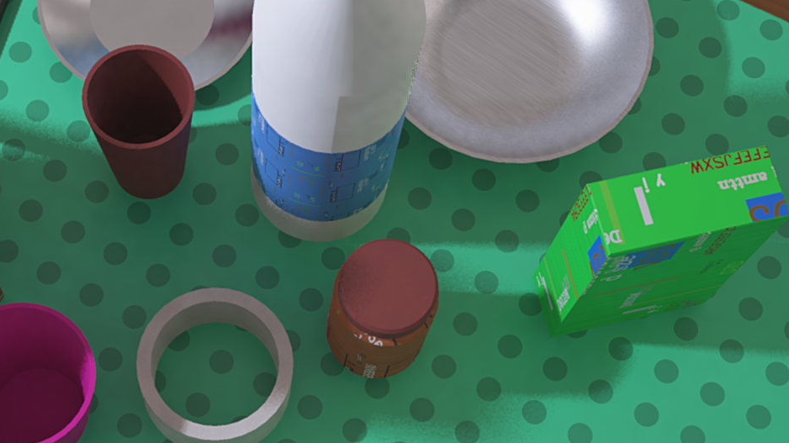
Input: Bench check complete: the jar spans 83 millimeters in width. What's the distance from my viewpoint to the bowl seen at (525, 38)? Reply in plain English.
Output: The depth is 1463 millimeters.
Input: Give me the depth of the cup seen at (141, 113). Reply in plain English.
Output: The camera is 1395 millimeters from the cup seen at (141, 113).
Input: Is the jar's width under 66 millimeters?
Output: nope
